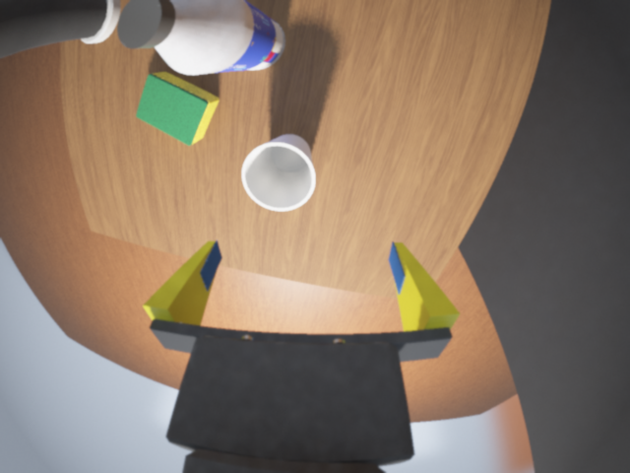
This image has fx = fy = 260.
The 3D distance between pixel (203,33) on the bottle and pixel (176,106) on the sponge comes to 19 cm.
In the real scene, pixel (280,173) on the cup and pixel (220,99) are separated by 13 cm, point to point.
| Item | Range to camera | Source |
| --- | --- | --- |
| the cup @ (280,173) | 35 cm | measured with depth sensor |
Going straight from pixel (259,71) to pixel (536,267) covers 62 cm.
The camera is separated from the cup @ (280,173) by 35 cm.
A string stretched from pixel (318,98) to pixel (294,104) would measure 3 cm.
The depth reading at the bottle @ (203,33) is 11 cm.
